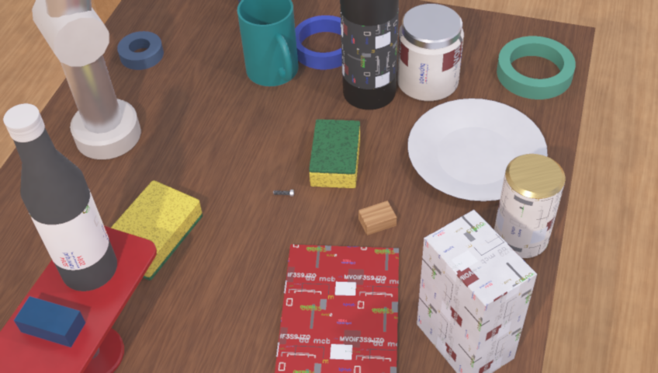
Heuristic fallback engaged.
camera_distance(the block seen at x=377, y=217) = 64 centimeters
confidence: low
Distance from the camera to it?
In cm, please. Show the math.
Actual size ≈ 4.3 cm
Opposite edges: (361, 223), (393, 212)
Apparent size = √((393 - 361)² + (223 - 212)²) = 34 px
Focal length ≈ 840 px
Distance = focal length × actual size / apparent size = 840 × 4.3 / 34 = 106.2 cm
